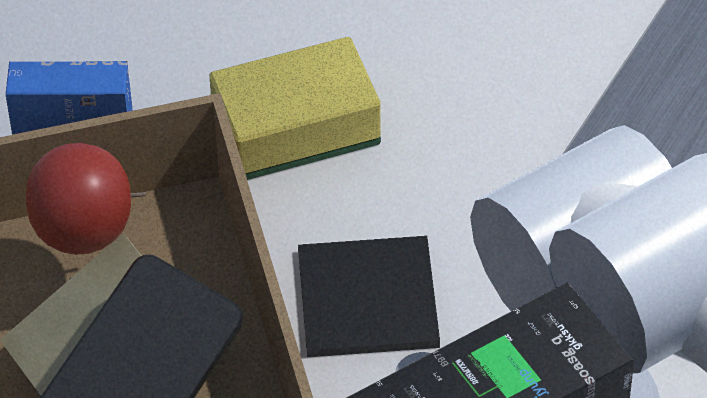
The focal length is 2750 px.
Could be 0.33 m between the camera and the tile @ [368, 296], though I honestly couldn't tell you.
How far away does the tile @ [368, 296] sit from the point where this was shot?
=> around 1.66 m
